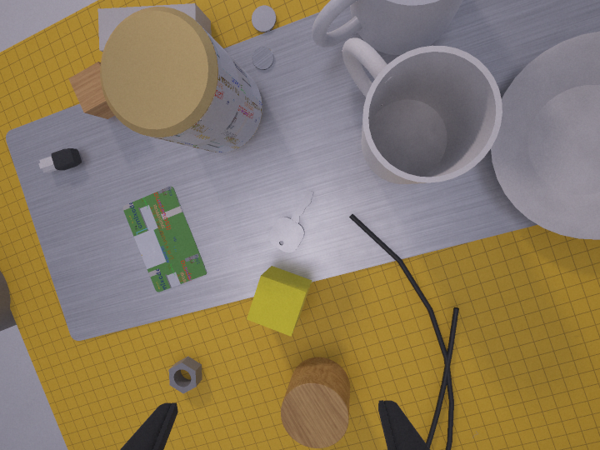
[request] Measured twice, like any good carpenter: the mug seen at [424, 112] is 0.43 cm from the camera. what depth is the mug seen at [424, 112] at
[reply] Roughly 29.7 cm. The 0.43 cm figure must have the wrong number or unit.
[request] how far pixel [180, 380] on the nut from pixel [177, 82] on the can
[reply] 26.6 cm
